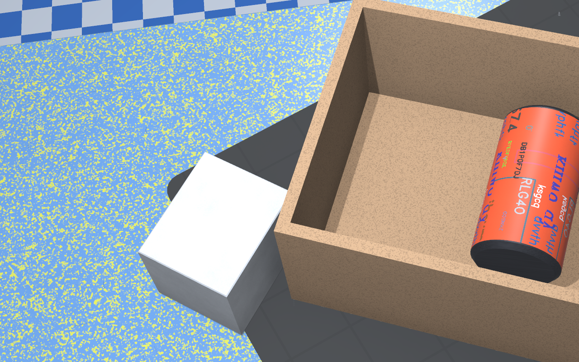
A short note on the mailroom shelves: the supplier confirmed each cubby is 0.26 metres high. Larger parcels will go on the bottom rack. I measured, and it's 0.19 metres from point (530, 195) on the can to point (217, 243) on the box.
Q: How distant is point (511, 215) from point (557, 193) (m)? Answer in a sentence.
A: I get 0.03 metres.
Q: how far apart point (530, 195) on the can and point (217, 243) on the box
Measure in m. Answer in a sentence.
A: That's given as 0.19 metres.
